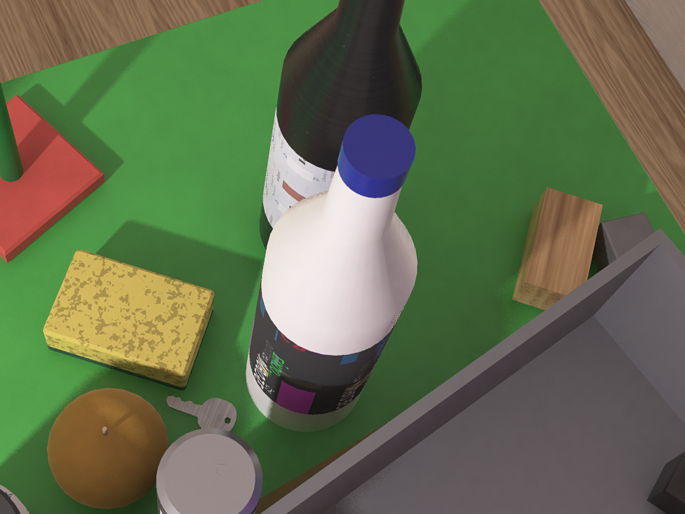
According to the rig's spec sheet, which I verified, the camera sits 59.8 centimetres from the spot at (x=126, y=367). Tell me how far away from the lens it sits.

59.8 centimetres.

